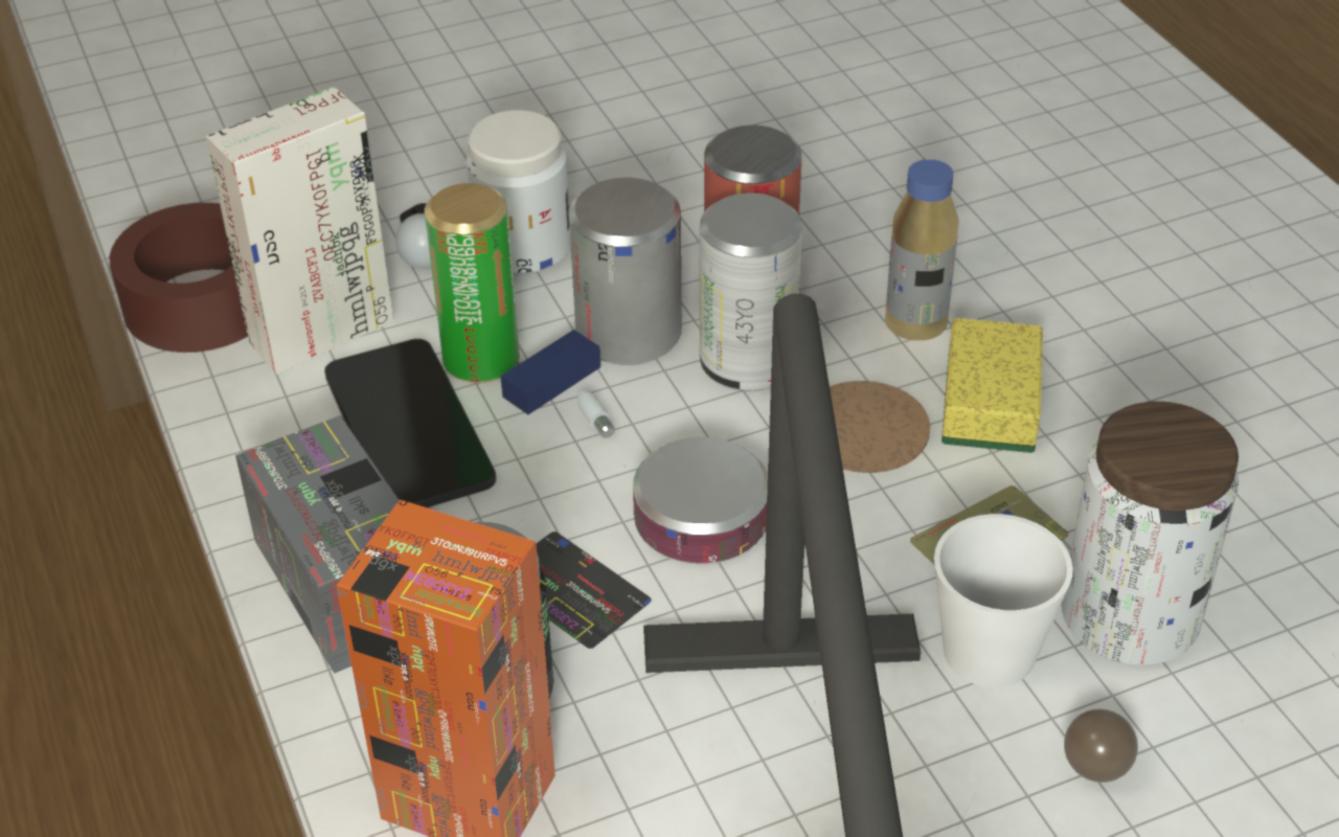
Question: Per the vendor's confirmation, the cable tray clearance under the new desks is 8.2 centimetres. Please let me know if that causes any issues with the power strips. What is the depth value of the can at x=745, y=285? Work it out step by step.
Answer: Actual span ~ 13.3 cm
Endpoints: (751, 194), (751, 390)
Span in the image = 390 - 194 = 196 px
Focal length ~ 1920 px
Depth = focal length * actual span / span in the image = 1920 * 13.3 / 196 = 130.3 cm
